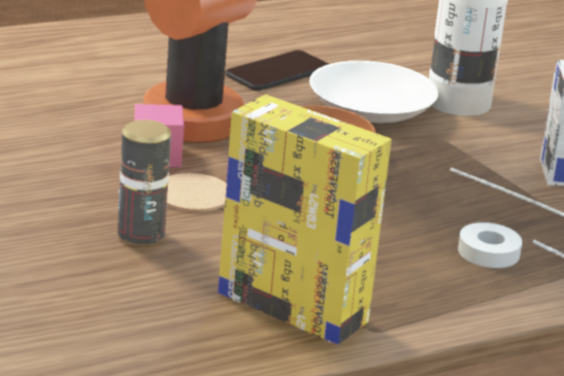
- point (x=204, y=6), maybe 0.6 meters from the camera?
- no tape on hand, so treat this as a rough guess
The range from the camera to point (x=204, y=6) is 2 meters.
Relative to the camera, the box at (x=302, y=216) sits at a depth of 1.6 meters.
